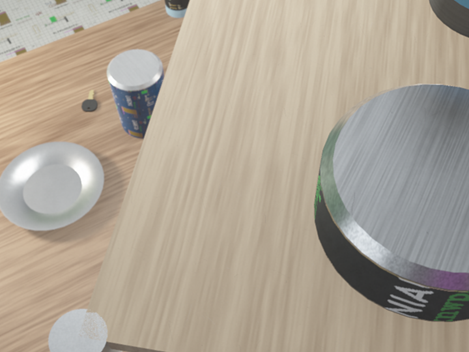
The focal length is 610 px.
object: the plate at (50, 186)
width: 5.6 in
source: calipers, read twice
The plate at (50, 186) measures 5.6 in across.
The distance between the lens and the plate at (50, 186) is 33 in.
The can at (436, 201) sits 7.9 in from the camera.
